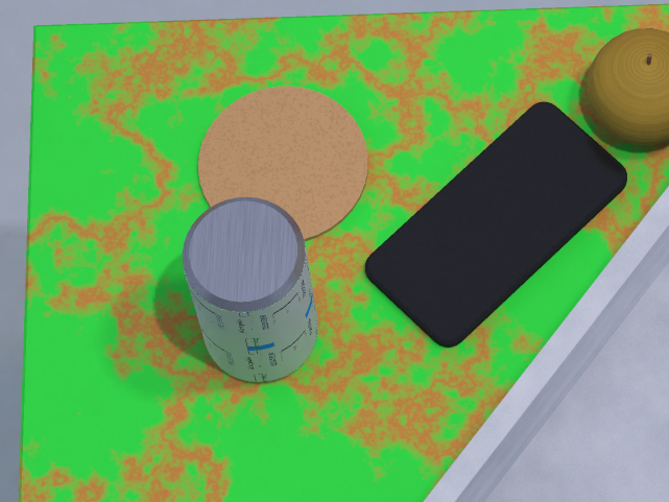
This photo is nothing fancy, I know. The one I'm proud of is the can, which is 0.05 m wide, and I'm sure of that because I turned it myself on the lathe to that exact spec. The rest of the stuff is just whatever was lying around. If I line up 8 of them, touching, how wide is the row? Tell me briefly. That comes to 0.4 m.
